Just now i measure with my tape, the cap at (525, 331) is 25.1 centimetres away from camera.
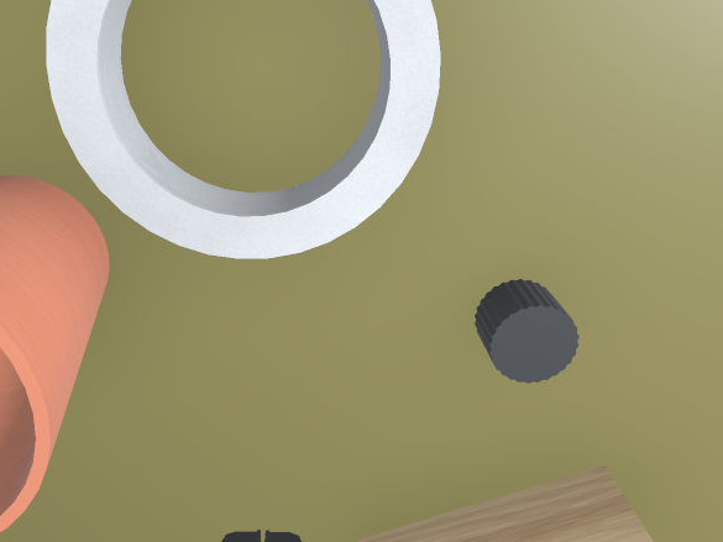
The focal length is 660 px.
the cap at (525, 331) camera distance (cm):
25.1
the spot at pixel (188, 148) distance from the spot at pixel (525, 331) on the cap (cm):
14.2
